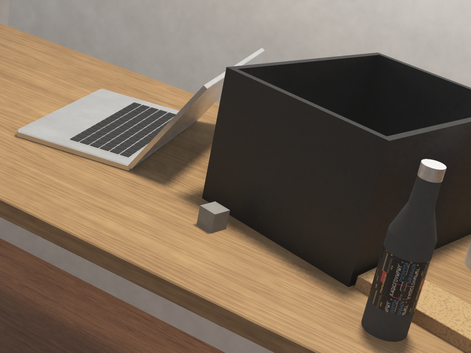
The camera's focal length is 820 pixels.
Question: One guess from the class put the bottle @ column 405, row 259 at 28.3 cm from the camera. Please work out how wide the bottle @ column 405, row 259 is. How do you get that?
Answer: Distance ~ 98.8 cm
Opposite edges: (384, 242), (431, 257)
Apparent size = sqrt((431 - 384)**2 + (257 - 242)**2) = 49 px
True size = distance * apparent size / focal length = 98.8 * 49 / 820 = 5.9 cm
